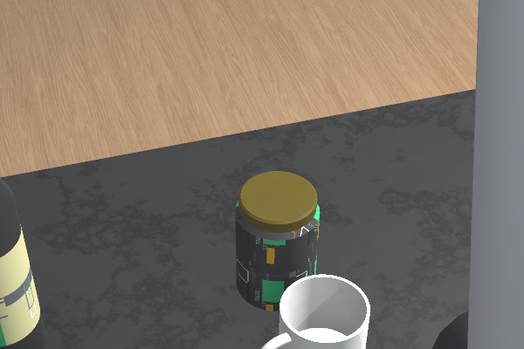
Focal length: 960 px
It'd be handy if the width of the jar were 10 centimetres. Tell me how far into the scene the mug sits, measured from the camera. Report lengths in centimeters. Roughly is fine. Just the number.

95

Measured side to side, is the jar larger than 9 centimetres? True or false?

false

